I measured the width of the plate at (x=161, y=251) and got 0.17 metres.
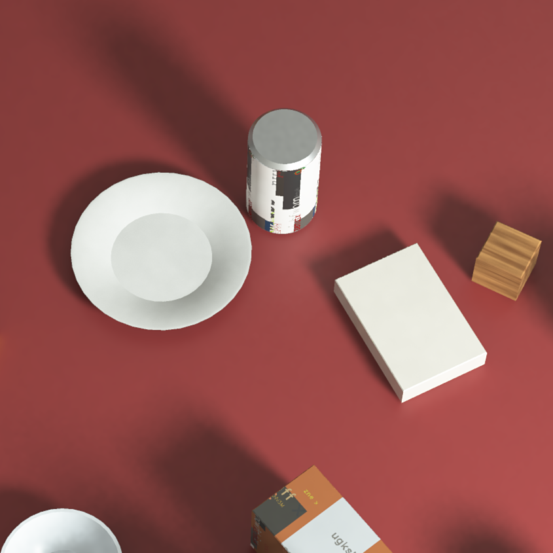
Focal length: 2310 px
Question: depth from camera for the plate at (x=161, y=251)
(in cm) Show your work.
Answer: True size ≈ 17.0 cm (your figure)
Opposite edges: (71, 251), (250, 251)
Apparent size = 250 - 71 = 179 px
Depth = focal length * true size / apparent size = 2310 * 17.0 / 179 = 219.4 cm
